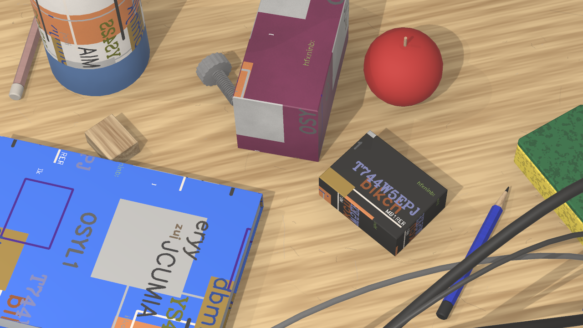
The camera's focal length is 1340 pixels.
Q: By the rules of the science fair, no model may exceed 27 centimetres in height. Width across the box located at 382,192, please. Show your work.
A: Depth ≈ 107.3 cm
Endpoints: (340, 157), (425, 226)
Apparent size = √((425 − 340)² + (226 − 157)²) = 109 px
Real size = depth × apparent size ÷ focal length = 107.3 × 109 ÷ 1340 = 8.7 cm
